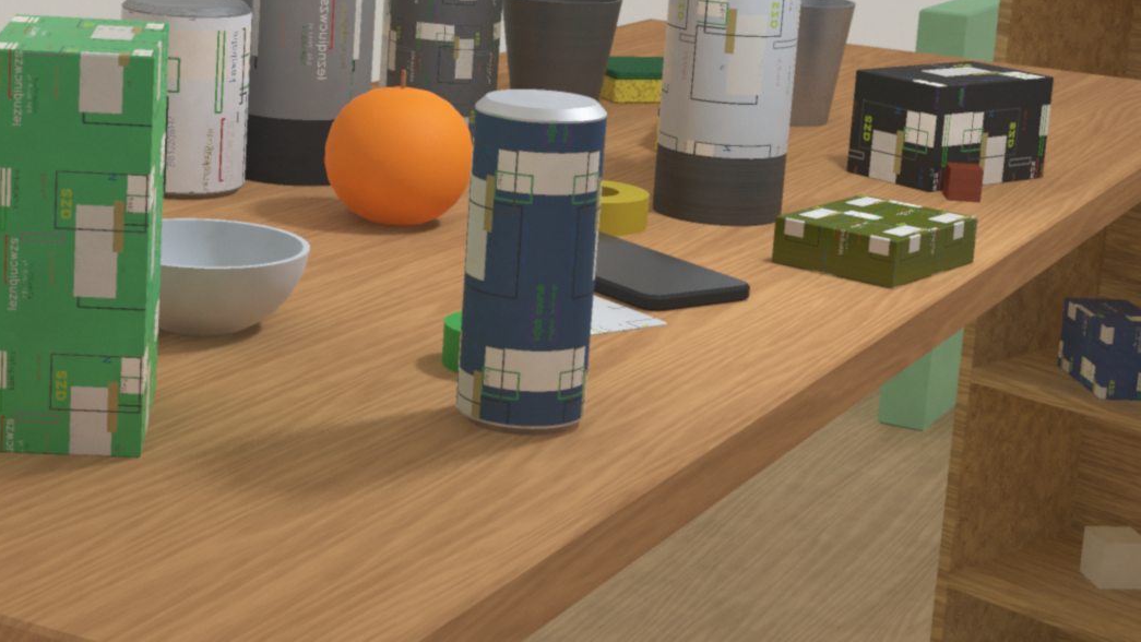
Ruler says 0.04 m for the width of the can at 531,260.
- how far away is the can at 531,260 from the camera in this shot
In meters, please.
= 0.73
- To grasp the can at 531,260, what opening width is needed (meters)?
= 0.04
